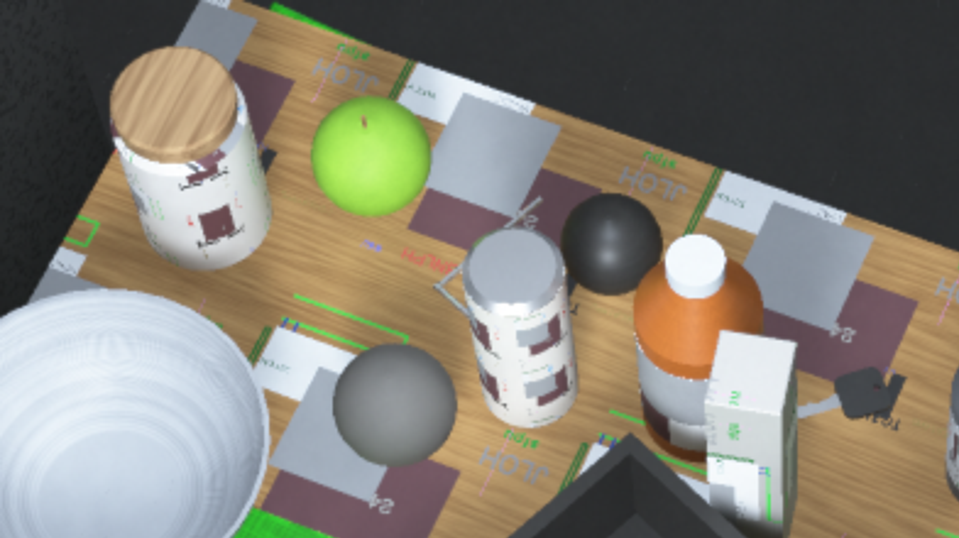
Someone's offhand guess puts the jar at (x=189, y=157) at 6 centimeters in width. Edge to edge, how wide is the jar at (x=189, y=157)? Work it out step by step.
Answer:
Distance ≈ 189.5 cm
Edges: (127, 179), (252, 137)
Size in the image = √((252 - 127)² + (179 - 137)²) = 132 px
Focal length ≈ 3540 px
True size = distance × size in the image / focal length = 189.5 × 132 / 3540 = 7.1 cm
